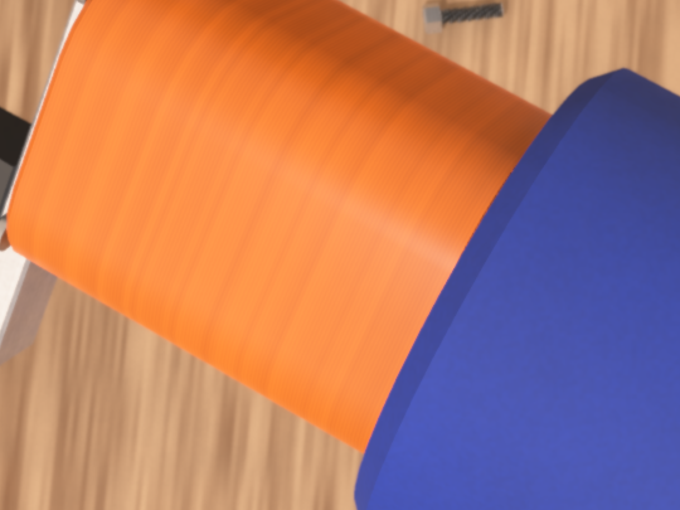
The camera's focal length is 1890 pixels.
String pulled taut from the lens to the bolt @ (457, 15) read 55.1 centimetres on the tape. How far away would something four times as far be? 220.4 centimetres.
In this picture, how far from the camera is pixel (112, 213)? 22 centimetres.
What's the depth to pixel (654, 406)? 19.1 centimetres.
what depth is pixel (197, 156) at 21.3 centimetres.
